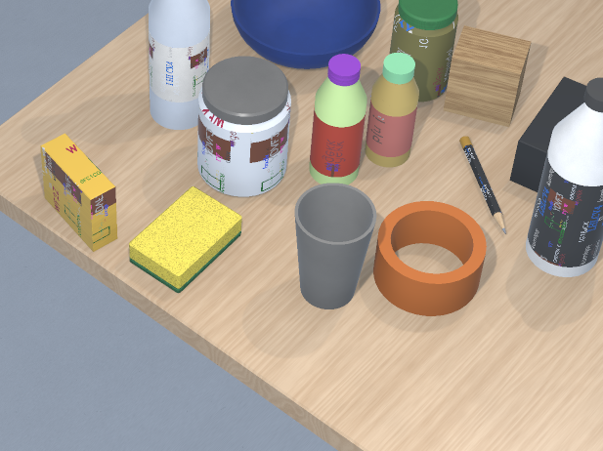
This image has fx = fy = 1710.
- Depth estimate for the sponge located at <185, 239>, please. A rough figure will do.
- 1.6 m
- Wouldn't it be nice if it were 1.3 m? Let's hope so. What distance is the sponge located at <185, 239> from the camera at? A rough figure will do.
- 1.6 m
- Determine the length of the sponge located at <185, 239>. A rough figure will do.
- 0.1 m
